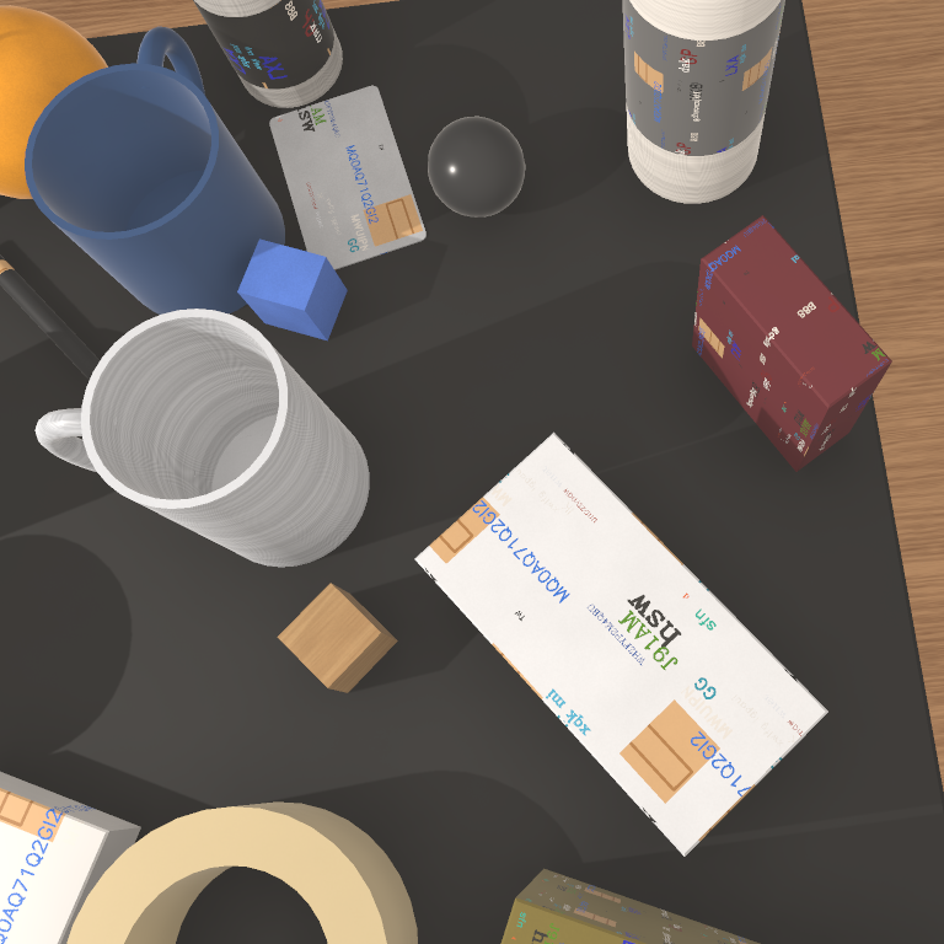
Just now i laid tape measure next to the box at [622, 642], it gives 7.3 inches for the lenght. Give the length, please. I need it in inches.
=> I'll go with the given 7.3 inches.
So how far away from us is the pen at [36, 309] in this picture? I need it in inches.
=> Depth: 26.3 inches.
